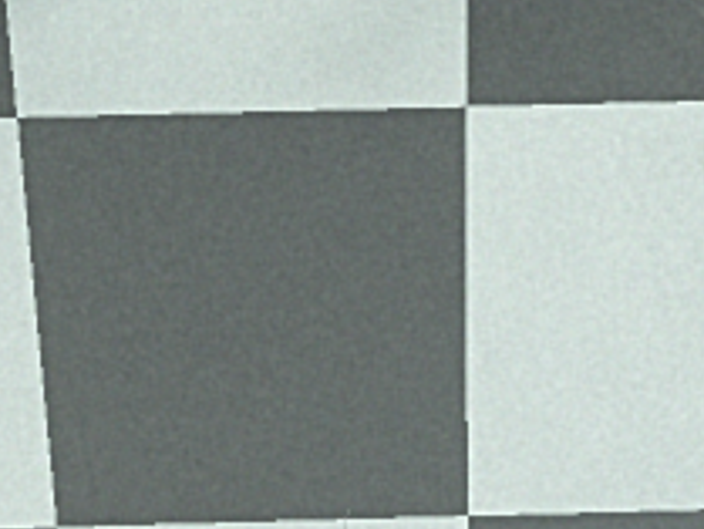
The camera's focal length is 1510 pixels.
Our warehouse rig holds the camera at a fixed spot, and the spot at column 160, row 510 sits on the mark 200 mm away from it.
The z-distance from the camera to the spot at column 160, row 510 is 200 mm.
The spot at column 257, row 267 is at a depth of 191 mm.
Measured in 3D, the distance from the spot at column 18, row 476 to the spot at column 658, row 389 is 85 mm.
